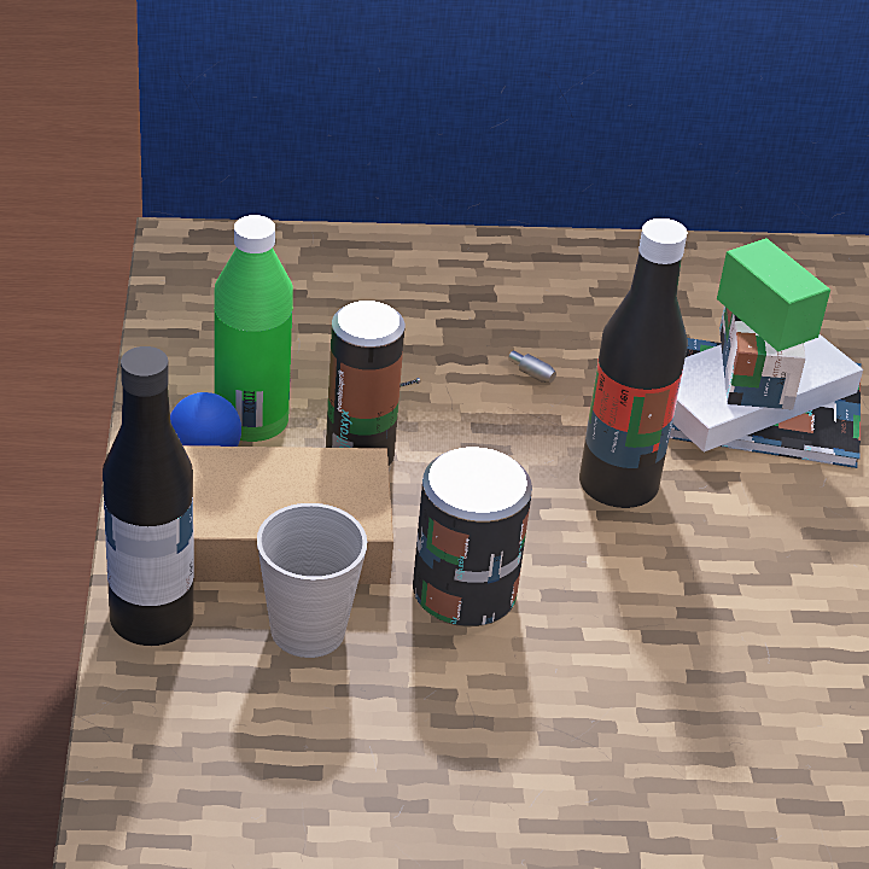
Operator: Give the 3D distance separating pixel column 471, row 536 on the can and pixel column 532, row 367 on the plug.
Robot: 0.3 metres
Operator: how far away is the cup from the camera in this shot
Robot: 1.4 metres
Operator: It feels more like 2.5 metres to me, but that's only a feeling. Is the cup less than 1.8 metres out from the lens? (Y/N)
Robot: Y
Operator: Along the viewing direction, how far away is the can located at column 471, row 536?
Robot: 1.3 metres
